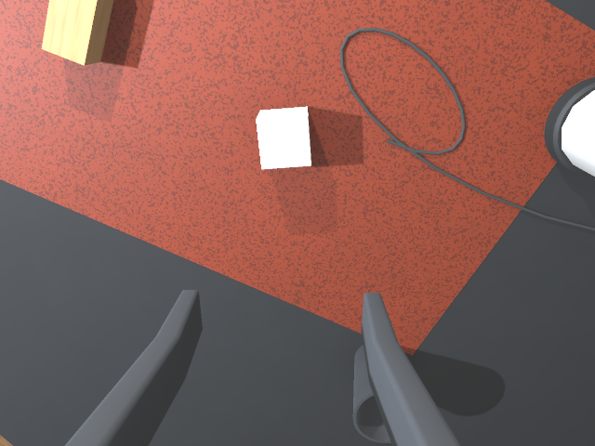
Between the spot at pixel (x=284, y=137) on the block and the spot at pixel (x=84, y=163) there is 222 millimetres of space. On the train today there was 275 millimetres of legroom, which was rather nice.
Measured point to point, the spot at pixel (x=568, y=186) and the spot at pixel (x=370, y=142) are 219 millimetres apart.
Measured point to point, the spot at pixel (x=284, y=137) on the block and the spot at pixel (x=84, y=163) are 222 millimetres apart.
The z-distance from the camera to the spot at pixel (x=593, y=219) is 512 millimetres.
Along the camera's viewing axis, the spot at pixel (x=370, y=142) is 480 millimetres out.
